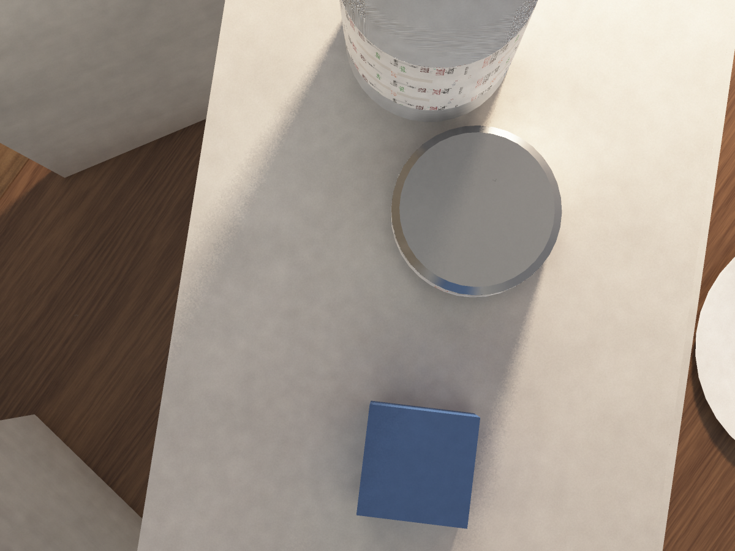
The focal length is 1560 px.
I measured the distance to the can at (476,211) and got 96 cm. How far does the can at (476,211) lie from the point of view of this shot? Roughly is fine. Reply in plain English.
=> The depth is 96 cm.
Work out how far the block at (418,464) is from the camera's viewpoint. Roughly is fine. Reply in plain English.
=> That's 93 cm.
